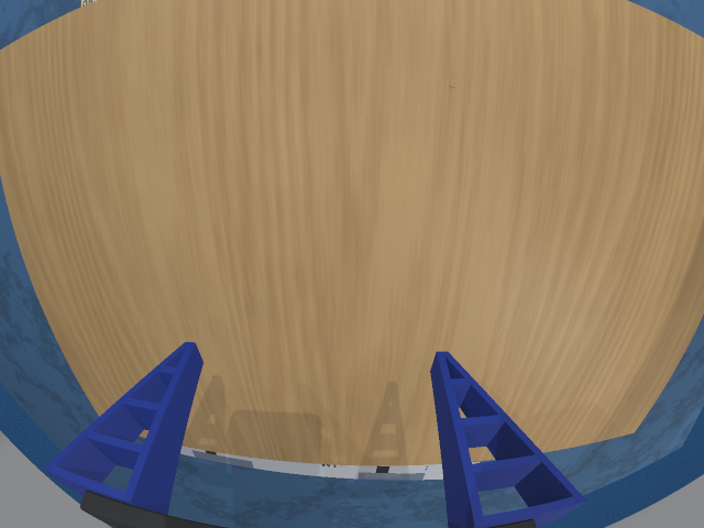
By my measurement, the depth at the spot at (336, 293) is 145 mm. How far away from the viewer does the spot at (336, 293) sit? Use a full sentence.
The camera is separated from the spot at (336, 293) by 145 mm.
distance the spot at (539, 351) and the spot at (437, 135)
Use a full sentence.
The vector from the spot at (539, 351) to the spot at (437, 135) has a length of 115 mm.
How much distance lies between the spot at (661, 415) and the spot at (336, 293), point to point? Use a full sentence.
The Euclidean distance from the spot at (661, 415) to the spot at (336, 293) measures 276 mm.
